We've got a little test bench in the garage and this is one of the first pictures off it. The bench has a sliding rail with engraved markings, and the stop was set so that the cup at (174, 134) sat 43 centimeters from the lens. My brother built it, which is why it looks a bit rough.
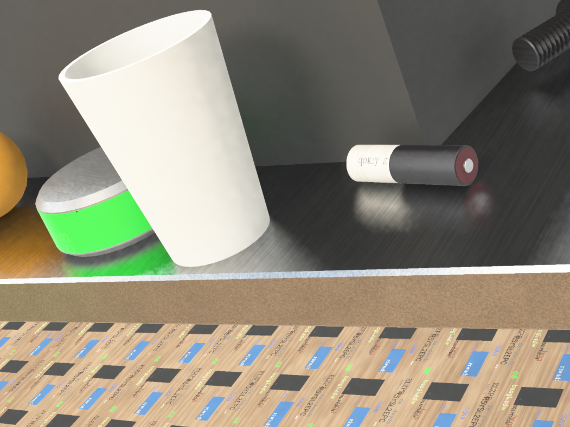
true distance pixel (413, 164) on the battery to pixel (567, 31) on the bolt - 13.3 centimeters
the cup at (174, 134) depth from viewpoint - 43 centimeters
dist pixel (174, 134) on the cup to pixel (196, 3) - 11.3 centimeters
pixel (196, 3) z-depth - 51.4 centimeters
